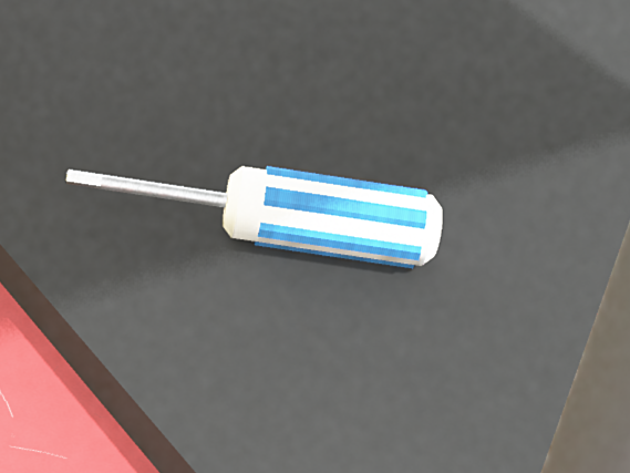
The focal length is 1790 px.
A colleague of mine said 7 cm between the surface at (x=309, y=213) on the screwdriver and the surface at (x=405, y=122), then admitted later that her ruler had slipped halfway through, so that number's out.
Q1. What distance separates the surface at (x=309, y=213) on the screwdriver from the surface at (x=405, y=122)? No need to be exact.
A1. 9 cm

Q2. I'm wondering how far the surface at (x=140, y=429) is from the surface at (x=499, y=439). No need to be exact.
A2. 9 cm

